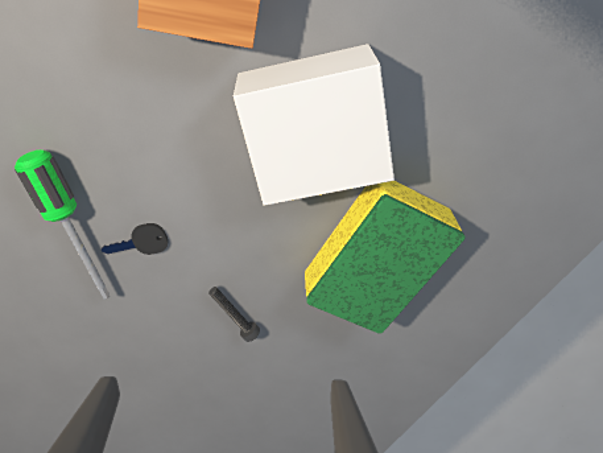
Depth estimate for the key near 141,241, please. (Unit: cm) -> around 36.8 cm
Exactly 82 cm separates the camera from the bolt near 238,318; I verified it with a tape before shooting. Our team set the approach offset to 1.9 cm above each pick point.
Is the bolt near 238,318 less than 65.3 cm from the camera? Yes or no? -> no
